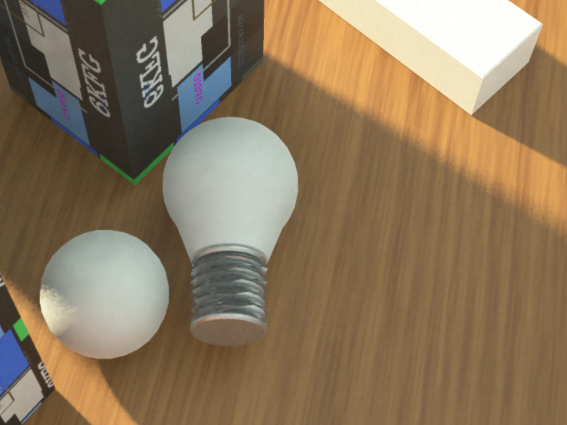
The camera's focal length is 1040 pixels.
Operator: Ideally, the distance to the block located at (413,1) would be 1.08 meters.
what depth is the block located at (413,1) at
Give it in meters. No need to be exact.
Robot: 0.4 meters
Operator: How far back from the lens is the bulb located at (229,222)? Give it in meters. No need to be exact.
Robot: 0.34 meters
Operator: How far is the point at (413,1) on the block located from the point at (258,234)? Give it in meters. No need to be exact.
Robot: 0.12 meters
